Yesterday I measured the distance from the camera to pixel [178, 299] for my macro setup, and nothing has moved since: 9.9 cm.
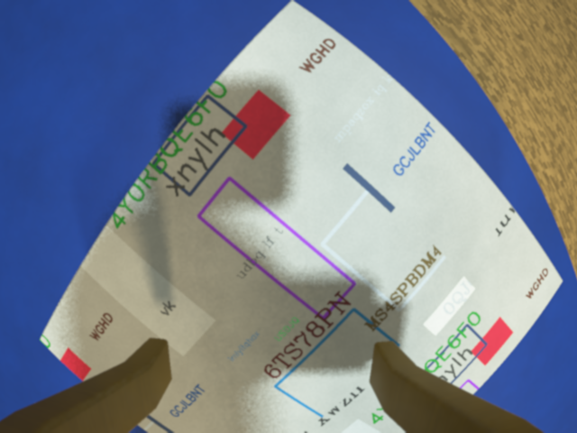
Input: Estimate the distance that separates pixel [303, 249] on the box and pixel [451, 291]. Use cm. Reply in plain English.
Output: 5.4 cm
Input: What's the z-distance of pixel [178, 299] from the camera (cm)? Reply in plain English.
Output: According to the information above, 9.9 cm.
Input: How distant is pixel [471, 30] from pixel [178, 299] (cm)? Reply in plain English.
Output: It comes to 99.2 cm.
